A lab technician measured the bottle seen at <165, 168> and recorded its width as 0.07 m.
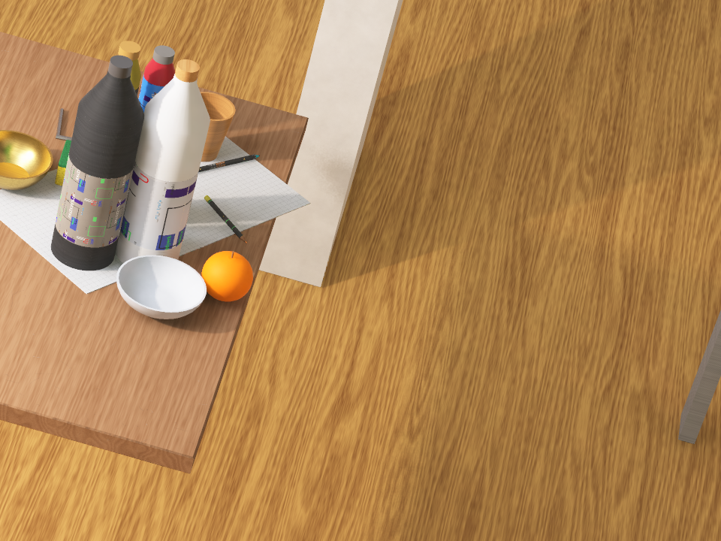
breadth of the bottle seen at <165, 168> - 0.07 m
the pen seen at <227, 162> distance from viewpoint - 3.41 m
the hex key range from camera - 3.41 m
